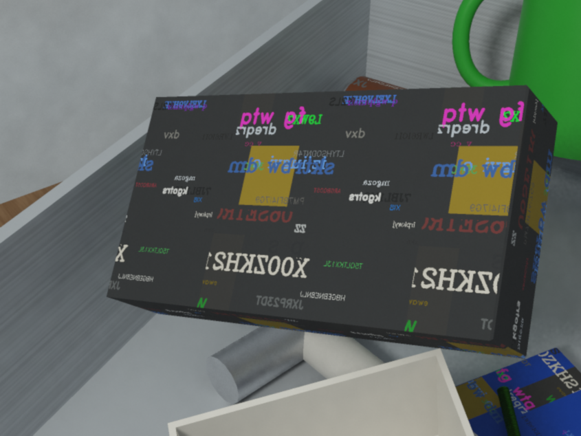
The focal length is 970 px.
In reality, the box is 3.8 in wide.
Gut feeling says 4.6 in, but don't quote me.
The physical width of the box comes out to 3.8 in.
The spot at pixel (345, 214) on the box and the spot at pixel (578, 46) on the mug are 8.4 in apart.
